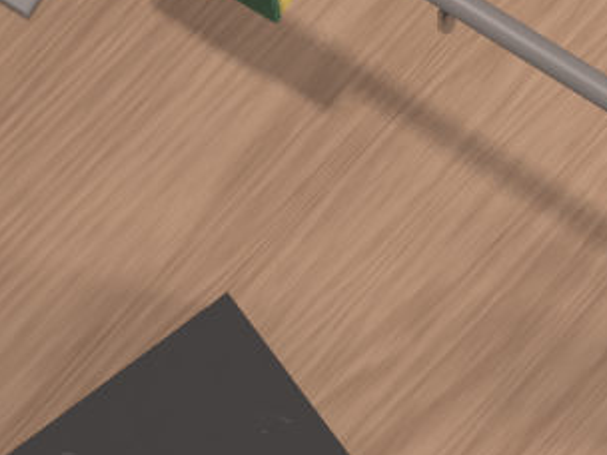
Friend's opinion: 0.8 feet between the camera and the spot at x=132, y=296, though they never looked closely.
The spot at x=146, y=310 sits 6.4 feet from the camera.
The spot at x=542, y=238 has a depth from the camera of 6.4 feet.
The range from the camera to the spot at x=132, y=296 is 6.4 feet.
